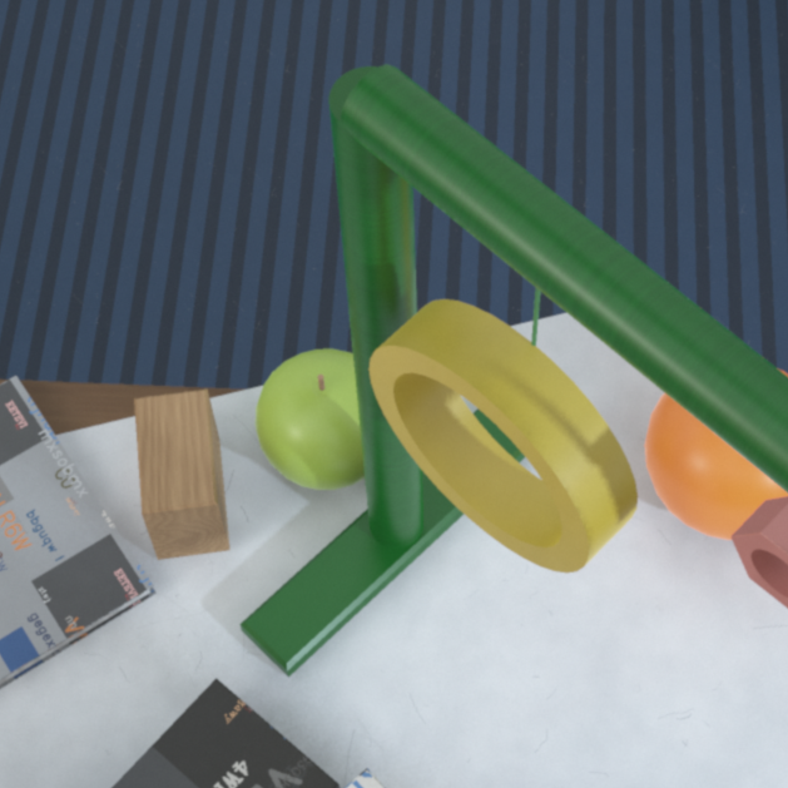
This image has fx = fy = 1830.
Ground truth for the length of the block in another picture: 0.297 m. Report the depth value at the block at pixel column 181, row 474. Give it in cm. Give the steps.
Physical span ≈ 7.2 cm
Opposite edges: (173, 393), (188, 555)
Span in the image = √((188 - 173)² + (555 - 393)²) = 163 px
Depth = focal length × physical span / span in the image = 1830 × 7.2 / 163 = 80.8 cm
